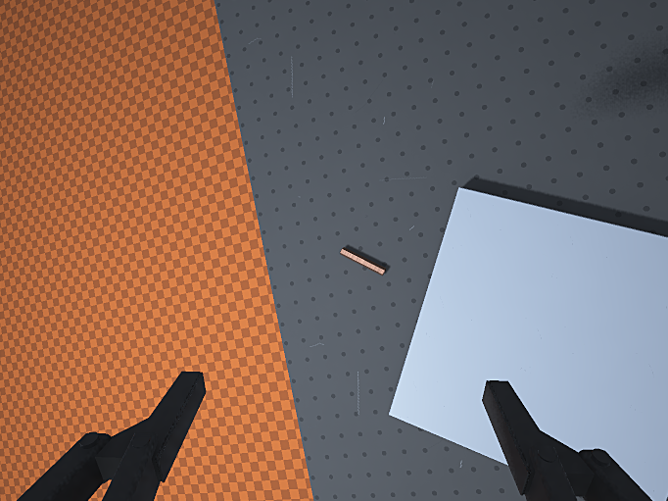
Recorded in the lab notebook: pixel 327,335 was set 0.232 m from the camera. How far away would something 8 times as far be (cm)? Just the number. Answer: 185.6
